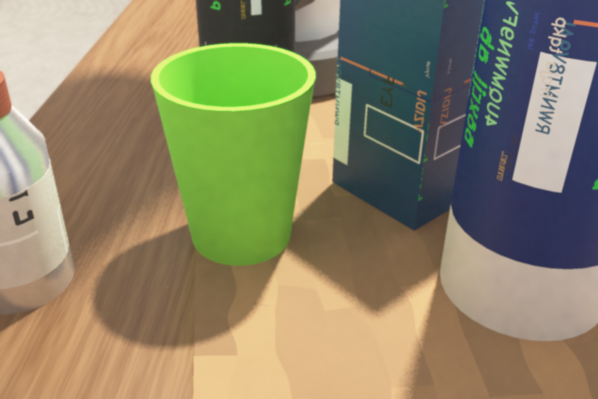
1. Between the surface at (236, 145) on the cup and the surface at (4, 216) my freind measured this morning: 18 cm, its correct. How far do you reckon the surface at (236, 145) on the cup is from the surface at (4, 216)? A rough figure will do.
18 cm
